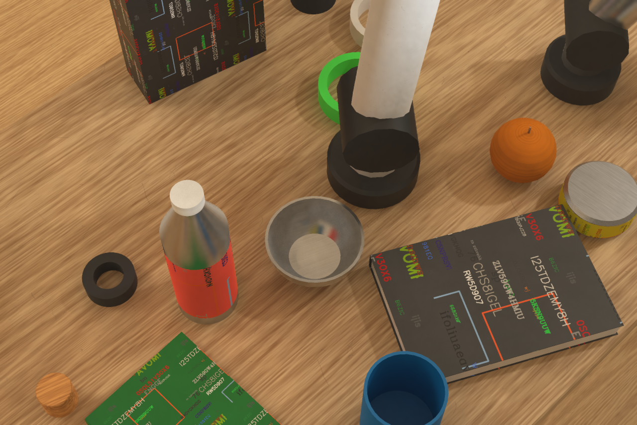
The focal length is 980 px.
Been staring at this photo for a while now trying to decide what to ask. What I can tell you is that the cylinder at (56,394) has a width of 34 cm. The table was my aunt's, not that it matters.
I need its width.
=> About 34 millimeters, going by the photo. Is 34 cm a typo?
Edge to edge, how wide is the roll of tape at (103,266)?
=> Roughly 55 millimeters.
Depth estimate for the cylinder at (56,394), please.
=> Roughly 953 millimeters.
